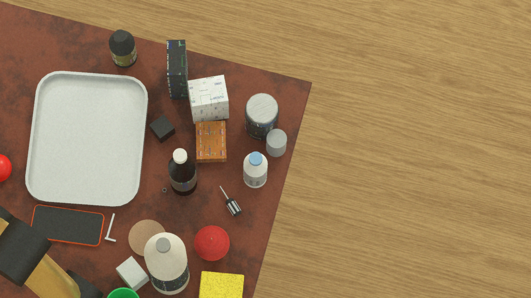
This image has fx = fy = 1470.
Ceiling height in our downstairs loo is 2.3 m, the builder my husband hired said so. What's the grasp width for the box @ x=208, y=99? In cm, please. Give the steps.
Depth ≈ 327.2 cm
Opposite edges: (190, 102), (227, 96)
Size in pixels = √((227 - 190)² + (102 - 96)²) = 37 px
True size = depth · size in pixels / focal length = 327.2 · 37 / 1470 = 8.2 cm
